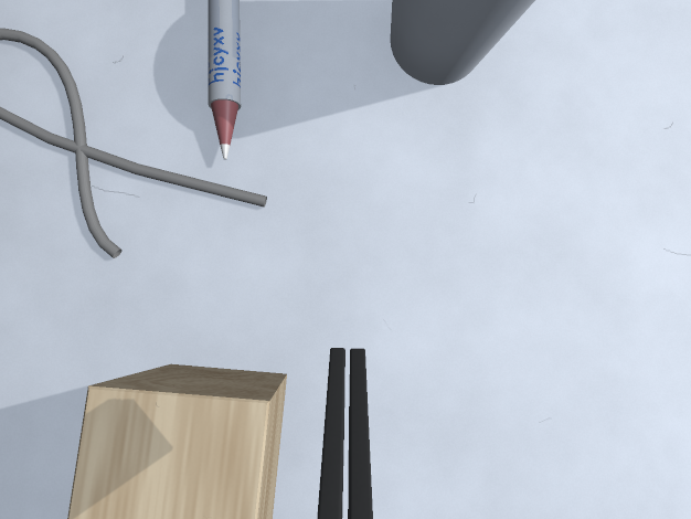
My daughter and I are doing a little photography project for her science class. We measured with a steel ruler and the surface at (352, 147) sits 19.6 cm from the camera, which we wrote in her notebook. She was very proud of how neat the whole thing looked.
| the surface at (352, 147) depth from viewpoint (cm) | 19.6 |
